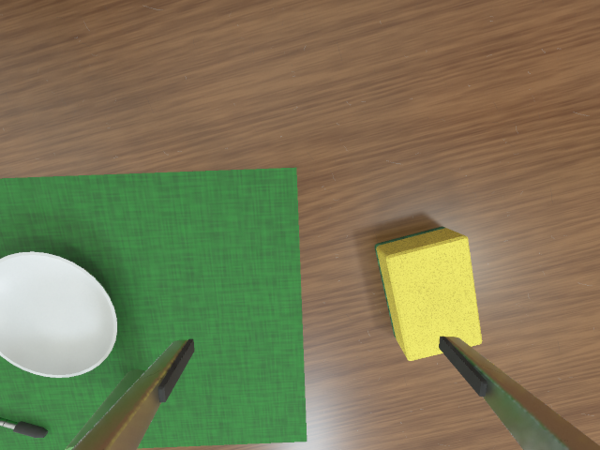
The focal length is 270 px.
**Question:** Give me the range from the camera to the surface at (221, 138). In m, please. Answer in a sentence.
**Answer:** The distance between the lens and the surface at (221, 138) is 0.242 m.

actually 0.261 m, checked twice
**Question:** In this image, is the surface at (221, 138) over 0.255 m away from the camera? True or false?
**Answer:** True.

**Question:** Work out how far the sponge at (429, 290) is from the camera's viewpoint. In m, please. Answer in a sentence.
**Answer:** The camera is separated from the sponge at (429, 290) by 0.254 m.

